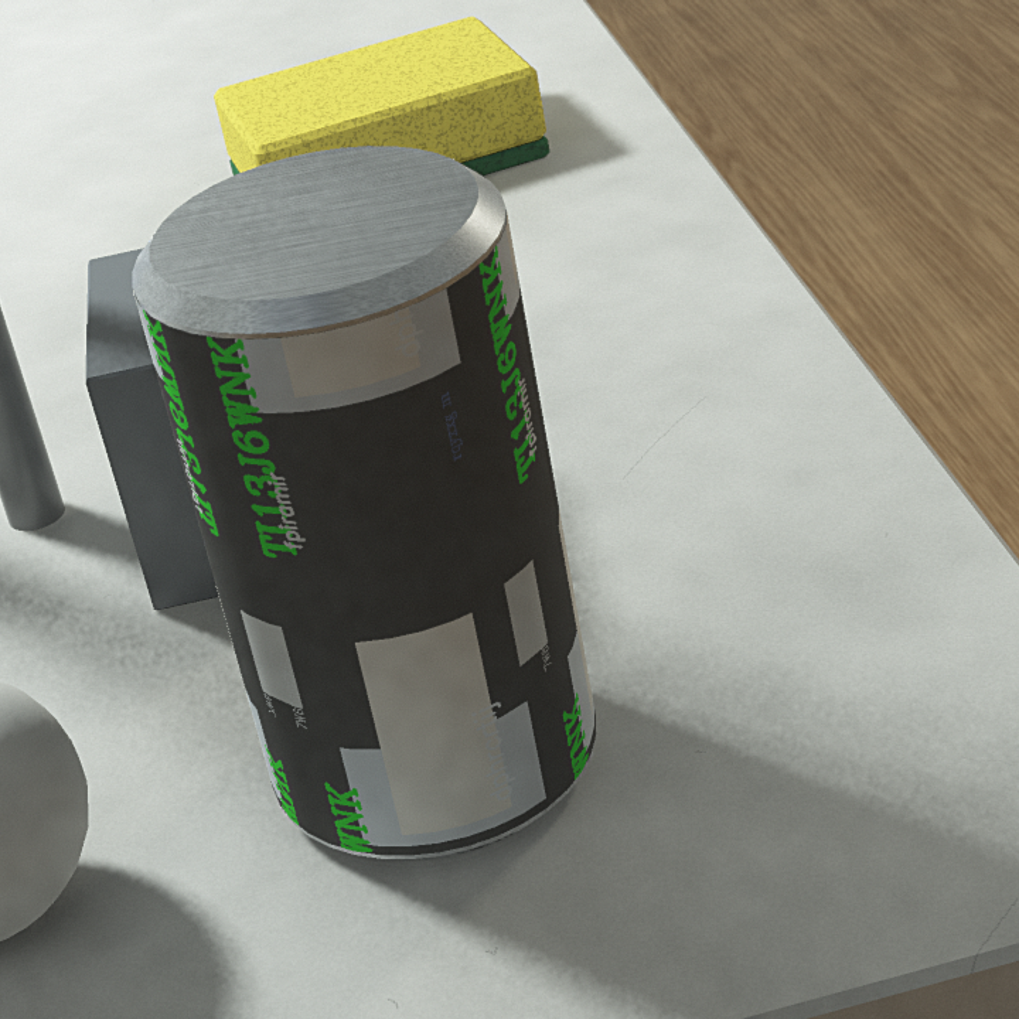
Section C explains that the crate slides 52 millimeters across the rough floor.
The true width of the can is 64 millimeters.
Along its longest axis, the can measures 132 millimeters.
